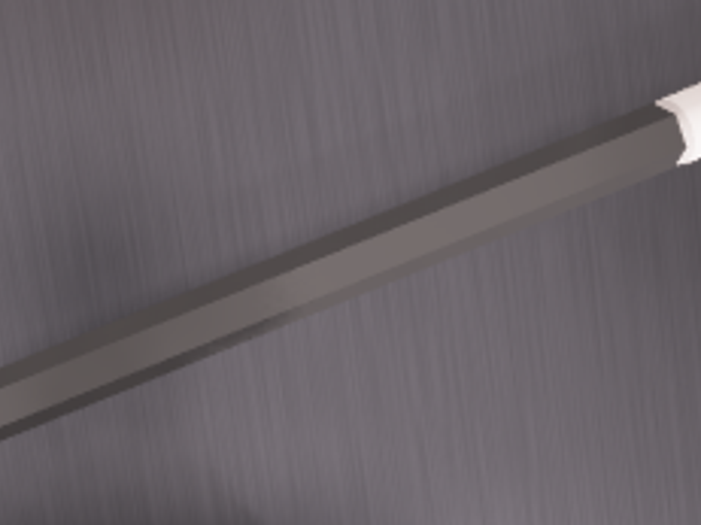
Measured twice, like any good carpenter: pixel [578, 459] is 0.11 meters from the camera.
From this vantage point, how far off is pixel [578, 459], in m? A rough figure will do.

0.11

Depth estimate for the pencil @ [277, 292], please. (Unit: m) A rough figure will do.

0.09

